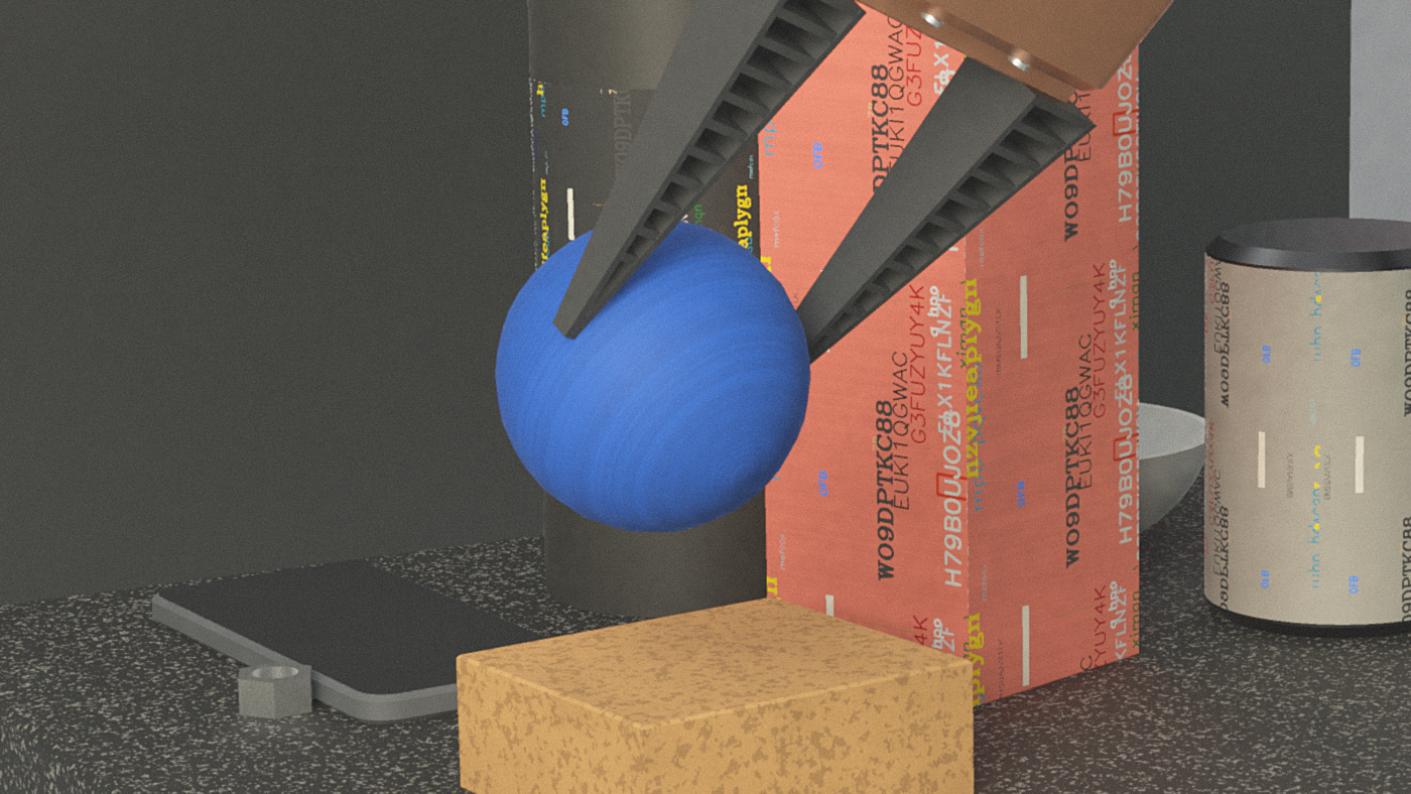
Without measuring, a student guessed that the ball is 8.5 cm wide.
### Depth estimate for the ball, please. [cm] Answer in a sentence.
Relative to the camera, the ball sits at a depth of 79.4 cm.

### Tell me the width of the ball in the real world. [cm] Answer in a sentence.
For the ball, the width is 6.5 cm.

